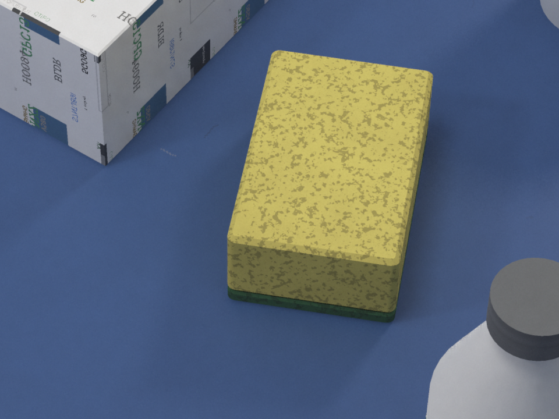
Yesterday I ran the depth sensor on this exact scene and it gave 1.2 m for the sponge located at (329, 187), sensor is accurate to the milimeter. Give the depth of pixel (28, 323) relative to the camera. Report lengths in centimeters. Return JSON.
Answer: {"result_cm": 120.6}
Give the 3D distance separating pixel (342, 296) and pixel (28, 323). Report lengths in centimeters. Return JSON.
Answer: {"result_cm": 16.9}
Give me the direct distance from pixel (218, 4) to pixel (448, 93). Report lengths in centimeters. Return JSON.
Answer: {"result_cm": 14.4}
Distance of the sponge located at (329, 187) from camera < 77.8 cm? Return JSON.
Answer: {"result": false}
